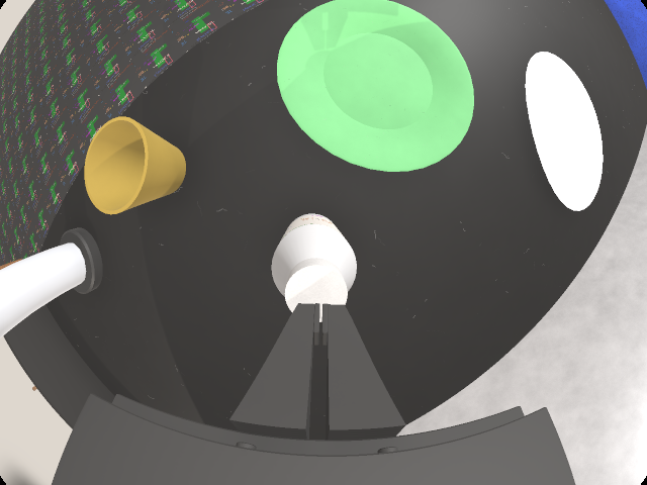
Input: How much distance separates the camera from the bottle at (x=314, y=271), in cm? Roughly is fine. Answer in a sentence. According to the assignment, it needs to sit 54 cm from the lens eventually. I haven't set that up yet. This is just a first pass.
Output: The depth is 11 cm.
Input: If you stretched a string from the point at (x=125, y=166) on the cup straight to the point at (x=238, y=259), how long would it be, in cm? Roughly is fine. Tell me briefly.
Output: Approximately 15 cm.
